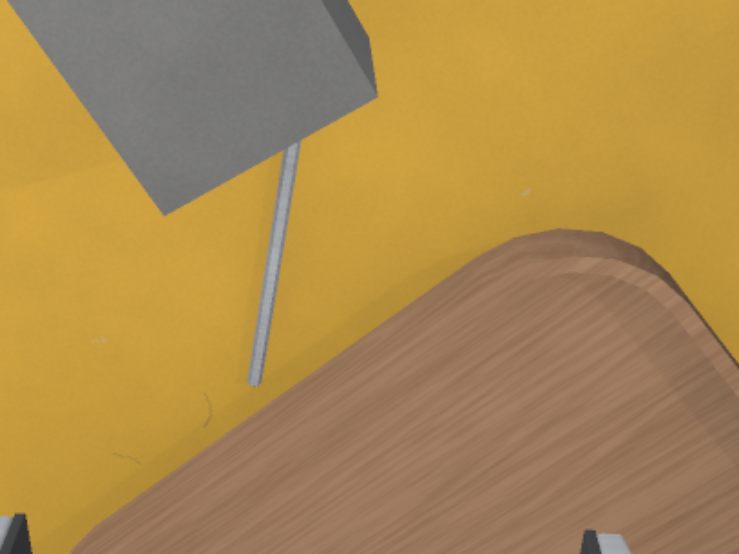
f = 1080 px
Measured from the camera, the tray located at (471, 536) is 28.2 cm away.
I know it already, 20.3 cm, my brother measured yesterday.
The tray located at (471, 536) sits 20.3 cm from the camera.
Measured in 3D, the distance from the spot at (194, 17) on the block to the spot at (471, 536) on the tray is 11.5 cm.
